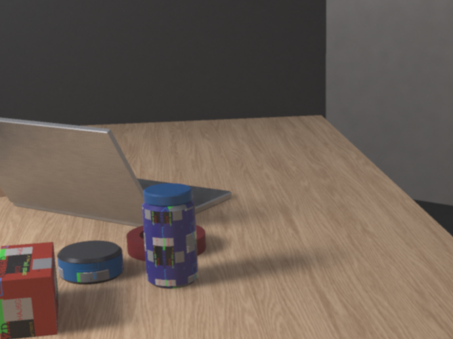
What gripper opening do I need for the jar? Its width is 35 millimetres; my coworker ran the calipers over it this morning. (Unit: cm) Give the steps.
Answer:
Physical span ≈ 3.5 cm, as given
There's nothing to calculate: the width is 3.5 cm.
